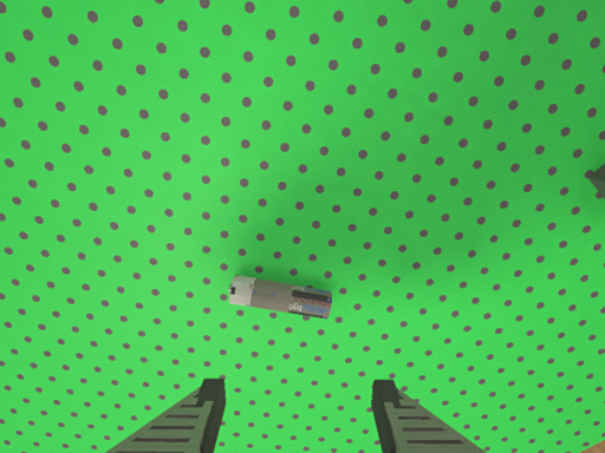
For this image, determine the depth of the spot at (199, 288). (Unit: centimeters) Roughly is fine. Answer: 18 centimeters.
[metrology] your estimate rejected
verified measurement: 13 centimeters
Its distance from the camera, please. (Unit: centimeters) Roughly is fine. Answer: 13 centimeters.
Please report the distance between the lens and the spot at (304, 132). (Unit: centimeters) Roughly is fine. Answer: 11 centimeters.
